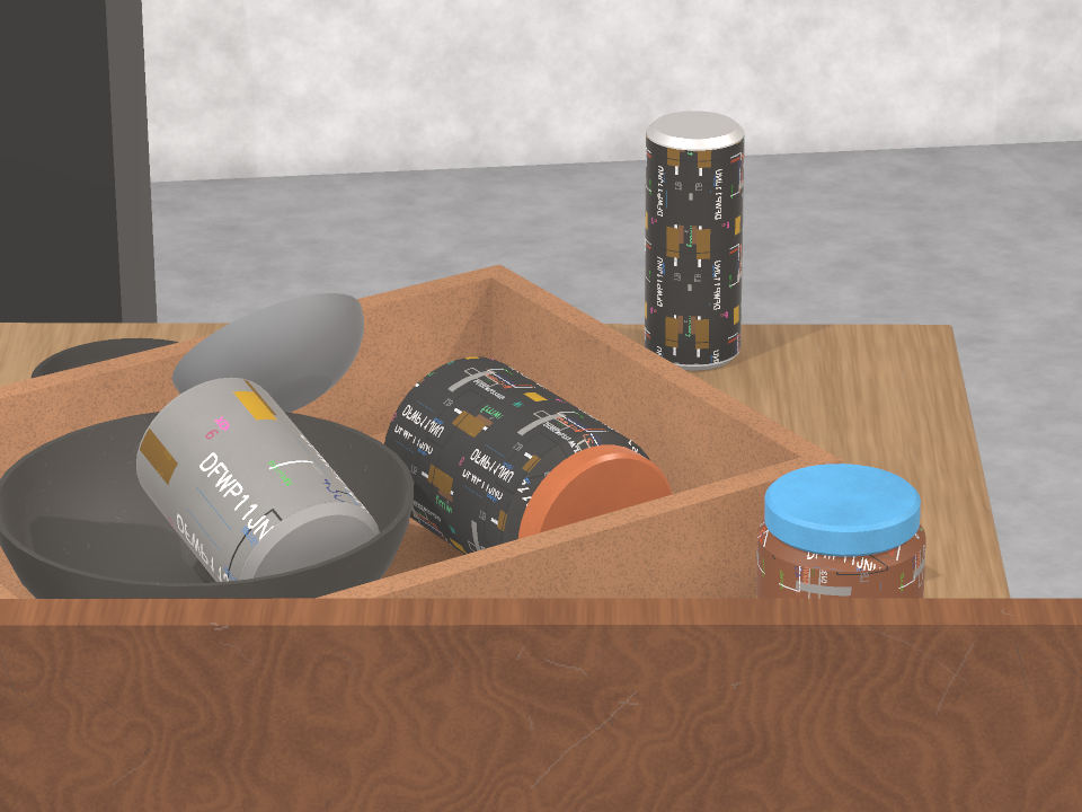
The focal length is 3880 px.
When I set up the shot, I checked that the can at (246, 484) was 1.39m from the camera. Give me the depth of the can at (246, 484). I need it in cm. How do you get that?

Distance from the camera = 139.0 cm (given)
So the depth is 139.0 cm.
